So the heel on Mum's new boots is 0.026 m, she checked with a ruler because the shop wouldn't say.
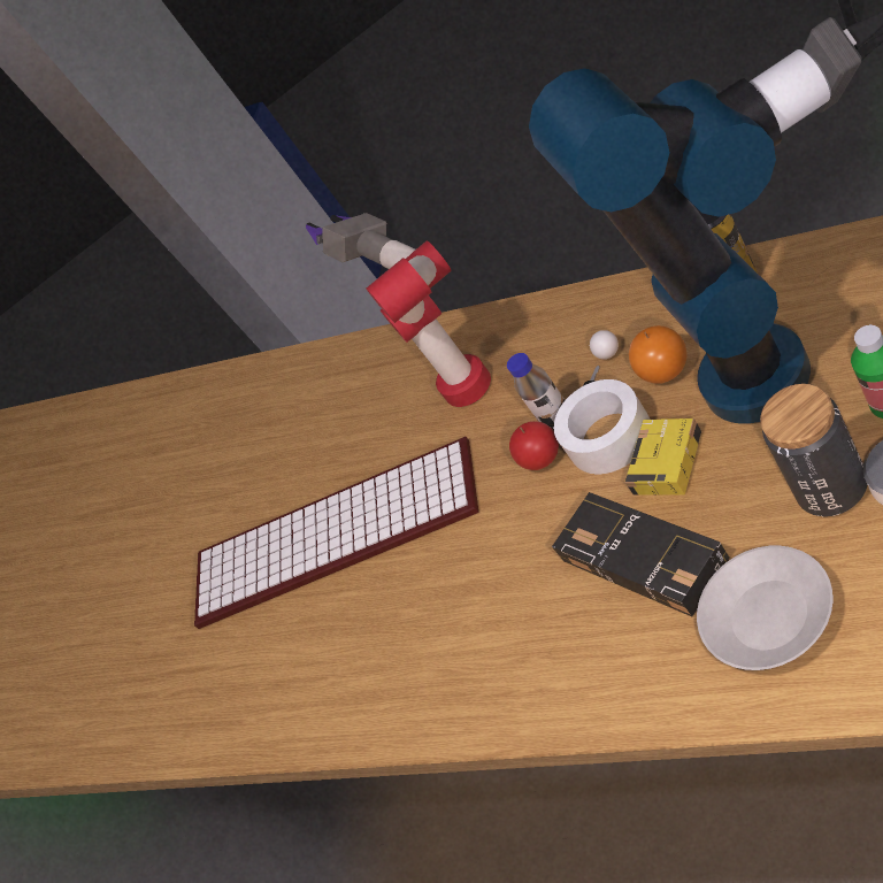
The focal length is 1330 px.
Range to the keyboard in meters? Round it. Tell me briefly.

Roughly 1.8 m.

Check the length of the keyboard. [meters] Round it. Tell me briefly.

around 0.4 m

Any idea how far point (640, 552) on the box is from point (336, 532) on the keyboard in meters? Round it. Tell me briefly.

Somewhere around 0.5 m.

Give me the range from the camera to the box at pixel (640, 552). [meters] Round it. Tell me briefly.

About 1.5 m.

